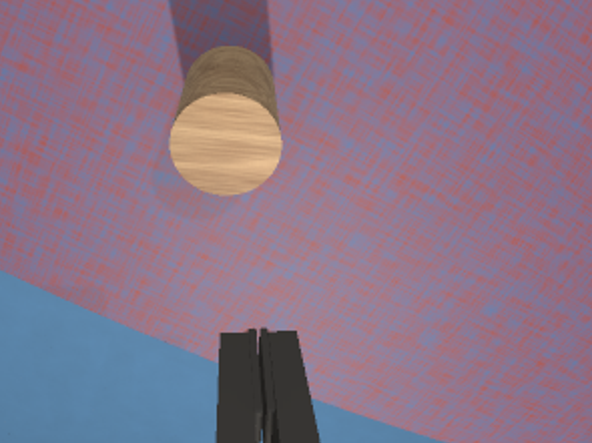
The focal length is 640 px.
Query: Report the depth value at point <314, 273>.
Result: ~366 millimeters
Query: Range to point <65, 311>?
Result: ~1474 millimeters
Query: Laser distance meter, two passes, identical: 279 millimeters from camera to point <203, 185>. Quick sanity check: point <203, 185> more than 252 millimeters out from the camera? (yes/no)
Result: yes
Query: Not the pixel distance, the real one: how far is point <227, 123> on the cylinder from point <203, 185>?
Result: ~32 millimeters
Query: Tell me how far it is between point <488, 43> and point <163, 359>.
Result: ~1543 millimeters
